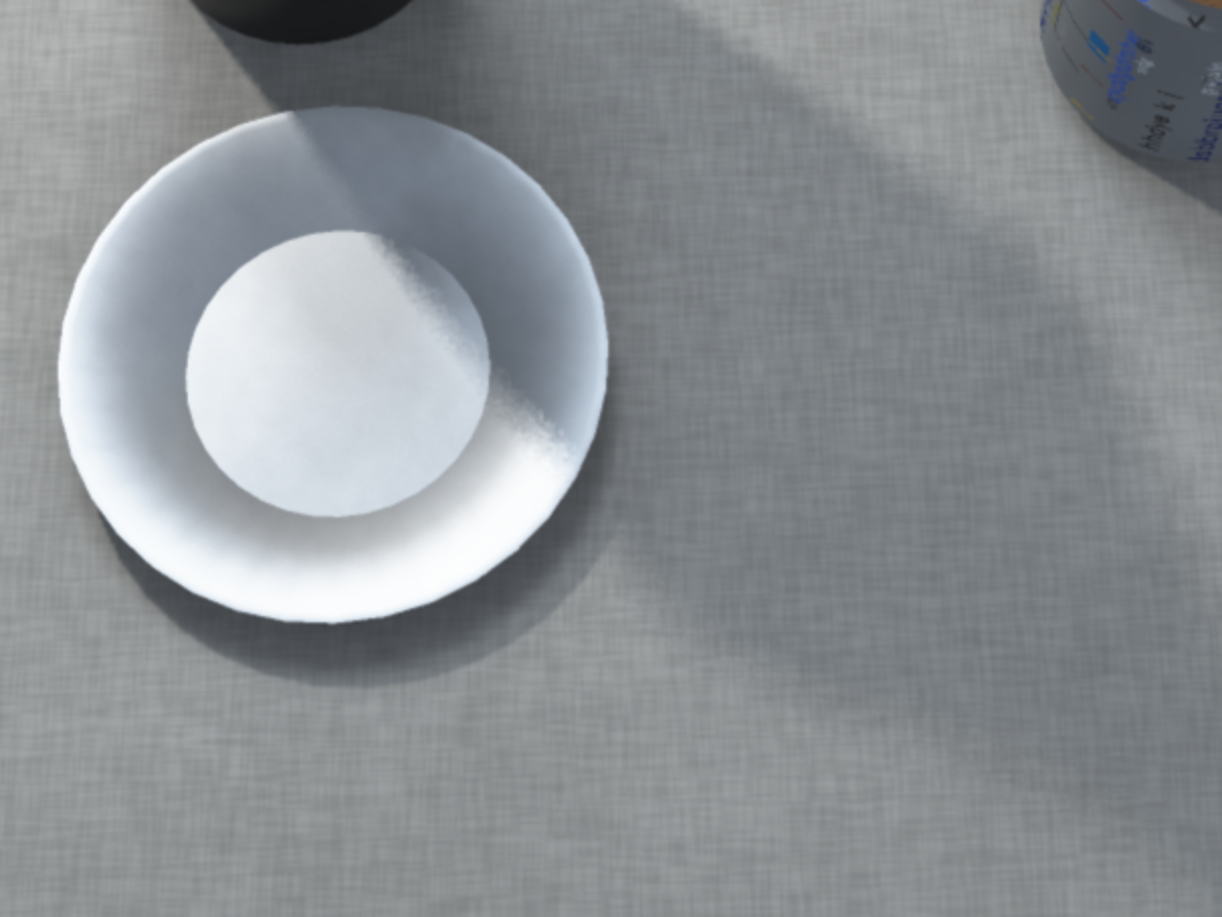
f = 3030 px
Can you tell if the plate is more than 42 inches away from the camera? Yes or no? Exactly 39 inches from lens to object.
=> no
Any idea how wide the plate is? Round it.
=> 7 inches
